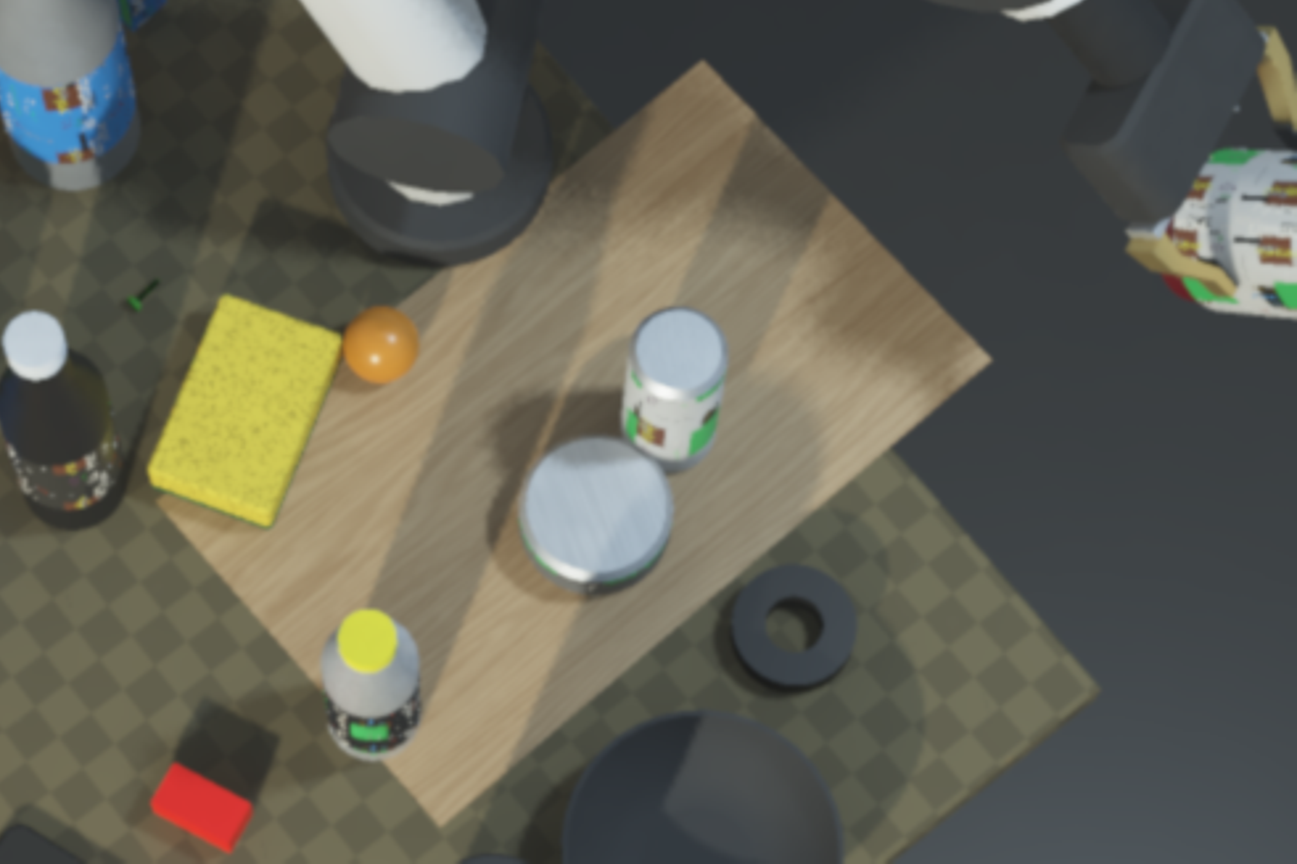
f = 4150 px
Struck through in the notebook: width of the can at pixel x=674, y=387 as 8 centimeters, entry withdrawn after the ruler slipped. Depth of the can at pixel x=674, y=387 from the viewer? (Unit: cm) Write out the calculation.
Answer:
Real size: about 5.1 cm
Edge pixels: (626, 381), (720, 397)
Apparent size = sqrt((720 - 626)^2 + (397 - 381)^2) = 95 px
Depth = focal length * real size / apparent size = 4150 * 5.1 / 95 = 222.8 cm
